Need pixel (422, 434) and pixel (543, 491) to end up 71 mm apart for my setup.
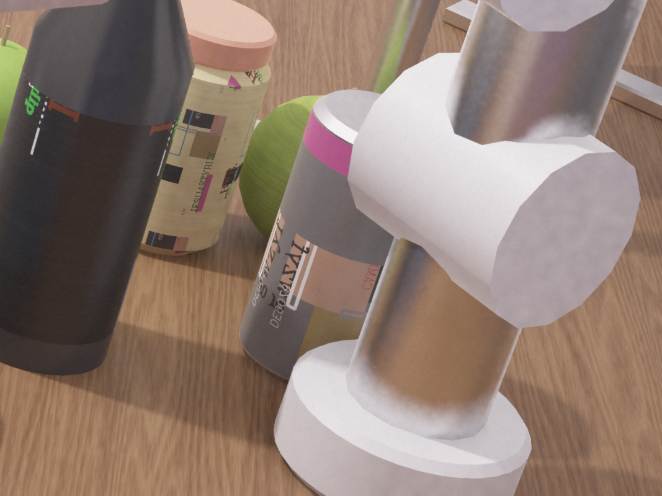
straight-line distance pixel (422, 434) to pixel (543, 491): 92 mm
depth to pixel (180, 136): 1173 mm
